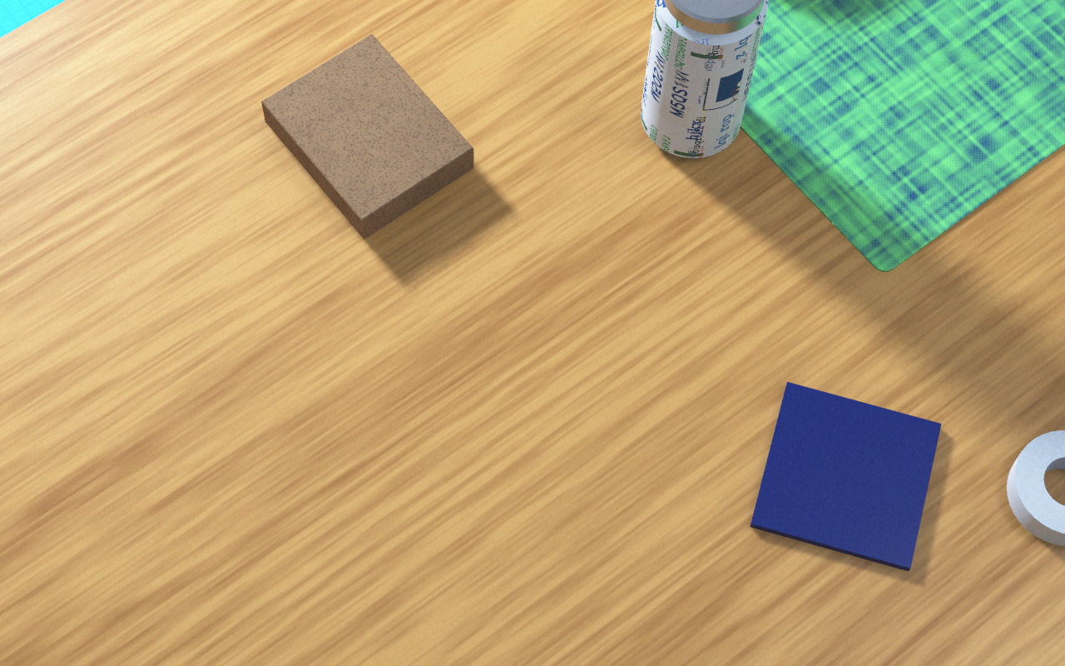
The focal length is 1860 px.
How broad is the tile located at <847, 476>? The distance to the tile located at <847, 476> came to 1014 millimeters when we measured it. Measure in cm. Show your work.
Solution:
Depth ≈ 101.4 cm, as given
Edge pixels: (768, 454), (925, 497)
Size in pixels = √((925 − 768)² + (497 − 454)²) = 163 px
Physical size = depth × size in pixels / focal length = 101.4 × 163 / 1860 = 8.9 cm
